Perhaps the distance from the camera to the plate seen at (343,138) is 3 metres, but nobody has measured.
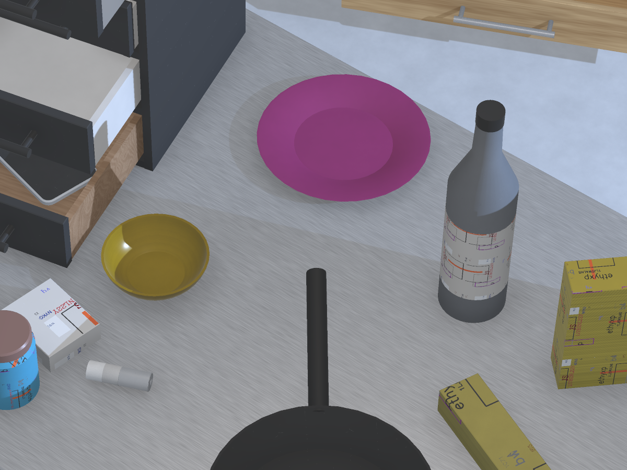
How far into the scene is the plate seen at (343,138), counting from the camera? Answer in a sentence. The distance from the camera to the plate seen at (343,138) is 2.96 metres.
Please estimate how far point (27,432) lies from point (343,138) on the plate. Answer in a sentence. The direct distance between point (343,138) on the plate and point (27,432) works out to 0.55 metres.
